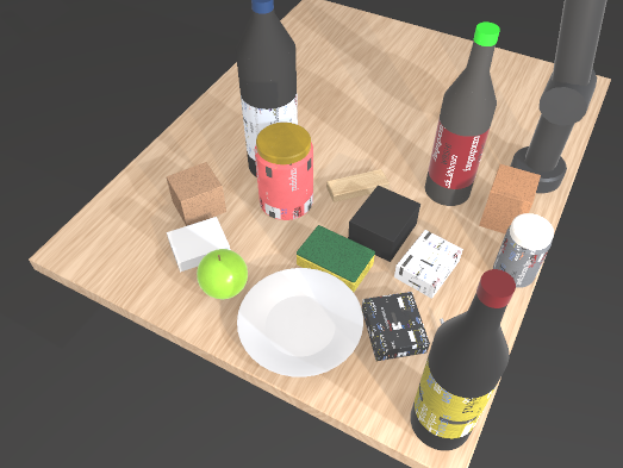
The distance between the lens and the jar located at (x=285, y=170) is 873 mm.
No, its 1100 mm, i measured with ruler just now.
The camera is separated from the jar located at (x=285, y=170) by 1100 mm.
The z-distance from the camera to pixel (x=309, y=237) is 1136 mm.
